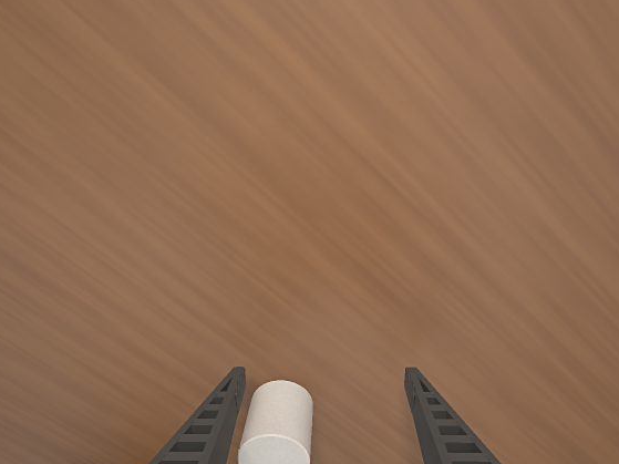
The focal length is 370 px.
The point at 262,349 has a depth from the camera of 16 centimetres.
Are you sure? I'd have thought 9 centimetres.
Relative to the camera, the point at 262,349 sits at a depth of 16 centimetres.
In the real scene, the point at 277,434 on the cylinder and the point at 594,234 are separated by 14 centimetres, point to point.
